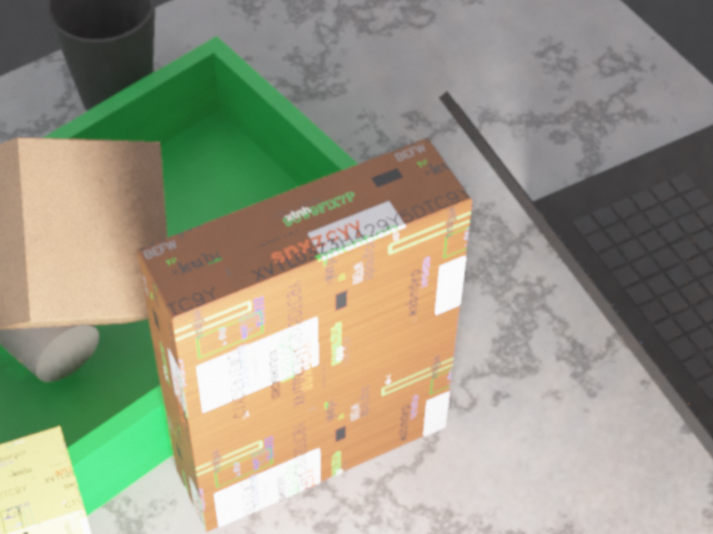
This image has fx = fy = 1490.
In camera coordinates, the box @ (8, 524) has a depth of 34.8 inches.
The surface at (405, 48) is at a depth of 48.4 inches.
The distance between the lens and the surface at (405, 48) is 48.4 inches.
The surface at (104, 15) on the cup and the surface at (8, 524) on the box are 19.4 inches apart.
